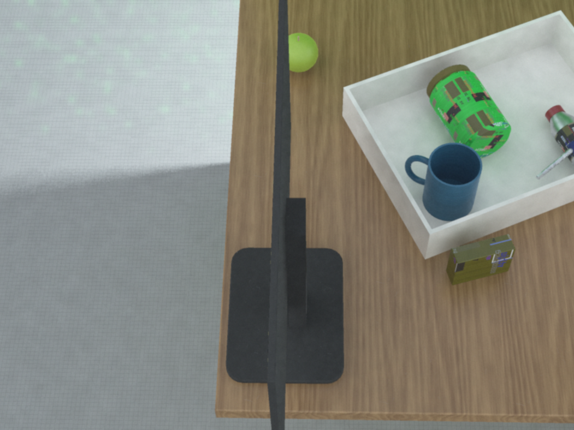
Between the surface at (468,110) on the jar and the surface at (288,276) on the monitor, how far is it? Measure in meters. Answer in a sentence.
The surface at (288,276) on the monitor and the surface at (468,110) on the jar are 0.45 m apart.
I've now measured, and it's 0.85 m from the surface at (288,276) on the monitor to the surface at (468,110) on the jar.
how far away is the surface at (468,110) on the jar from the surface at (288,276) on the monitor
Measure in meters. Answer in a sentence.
Taking depth into account, the surface at (288,276) on the monitor and the surface at (468,110) on the jar are 0.85 m apart.
